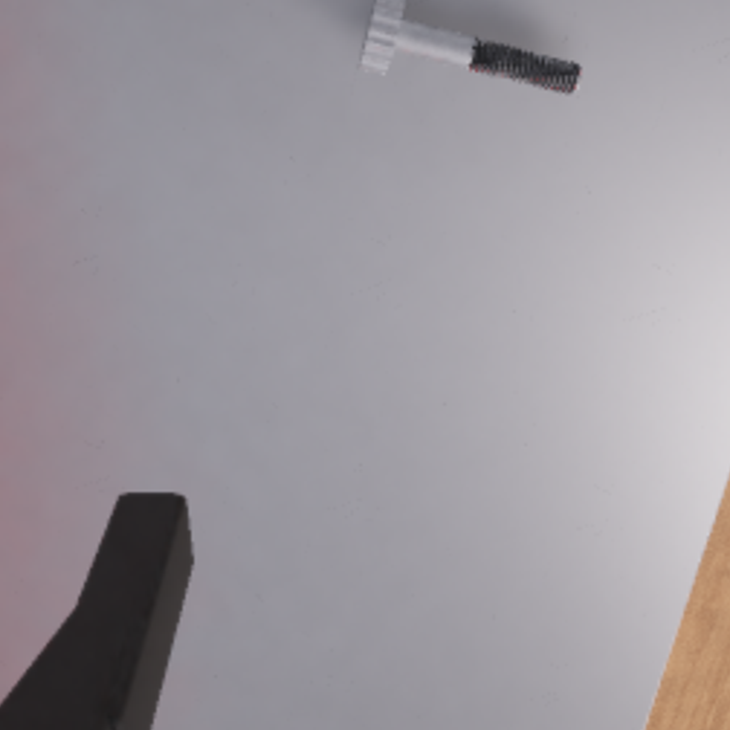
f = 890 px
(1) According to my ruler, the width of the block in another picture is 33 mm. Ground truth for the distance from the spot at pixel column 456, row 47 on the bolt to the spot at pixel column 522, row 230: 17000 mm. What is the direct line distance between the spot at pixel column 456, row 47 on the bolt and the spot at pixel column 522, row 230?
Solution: I think there's been a mix-up: it looks like 114 mm, not 17000 mm.
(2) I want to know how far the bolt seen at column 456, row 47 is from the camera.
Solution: 374 mm or so.
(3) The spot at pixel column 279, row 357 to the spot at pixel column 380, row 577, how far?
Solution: They're about 174 mm apart.
